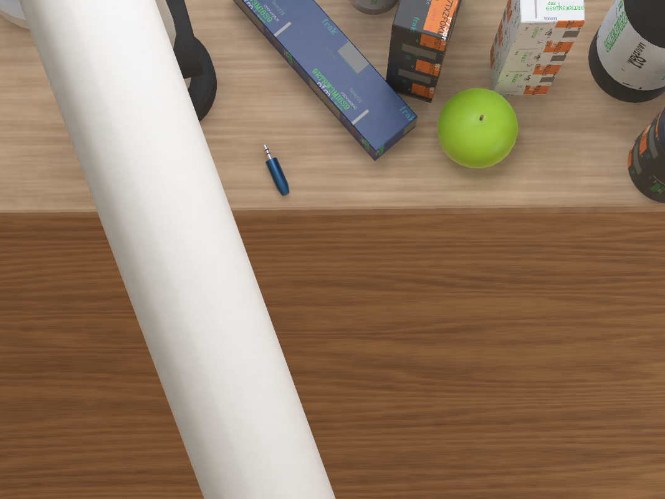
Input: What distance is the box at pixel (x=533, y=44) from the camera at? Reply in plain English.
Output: The depth of the box at pixel (x=533, y=44) is 1.045 m.
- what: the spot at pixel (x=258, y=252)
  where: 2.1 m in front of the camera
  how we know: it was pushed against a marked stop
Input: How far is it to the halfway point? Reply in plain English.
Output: Going by the figure you gave, it's 1.05 m.
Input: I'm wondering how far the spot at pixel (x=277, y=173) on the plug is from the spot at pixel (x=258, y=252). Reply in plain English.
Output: The distance from the spot at pixel (x=277, y=173) on the plug to the spot at pixel (x=258, y=252) is 0.922 m.
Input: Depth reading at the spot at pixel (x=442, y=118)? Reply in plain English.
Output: The depth of the spot at pixel (x=442, y=118) is 1.154 m.
